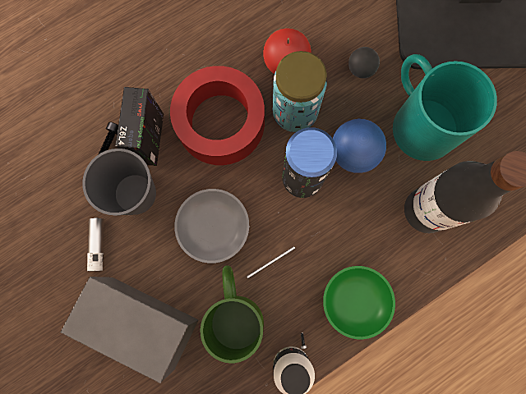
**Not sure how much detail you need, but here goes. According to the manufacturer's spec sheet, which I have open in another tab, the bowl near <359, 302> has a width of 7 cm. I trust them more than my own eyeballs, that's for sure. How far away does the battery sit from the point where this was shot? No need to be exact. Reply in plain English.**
The depth is 50 cm.

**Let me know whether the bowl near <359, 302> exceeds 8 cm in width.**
no

